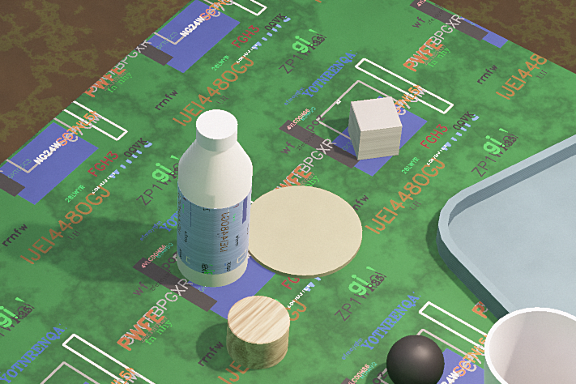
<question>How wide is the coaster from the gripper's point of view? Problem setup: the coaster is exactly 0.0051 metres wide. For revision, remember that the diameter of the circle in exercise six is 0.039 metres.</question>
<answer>0.0051 metres can't be right. It looks like about 0.09 metres.</answer>
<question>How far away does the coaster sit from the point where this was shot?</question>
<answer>1.65 metres.</answer>
